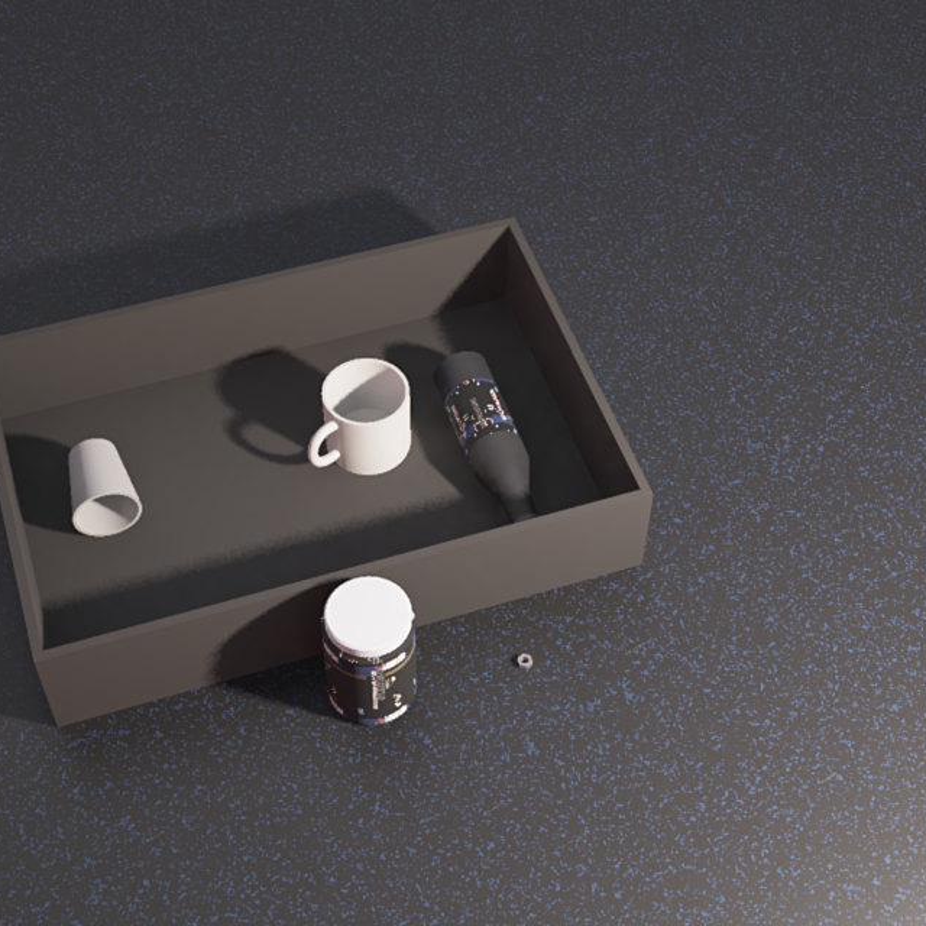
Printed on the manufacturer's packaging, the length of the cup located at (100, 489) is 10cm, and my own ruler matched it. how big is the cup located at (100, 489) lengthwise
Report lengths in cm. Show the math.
Real span ≈ 10.0 cm (as stated)
There's nothing to calculate: the length is 10.0 cm.
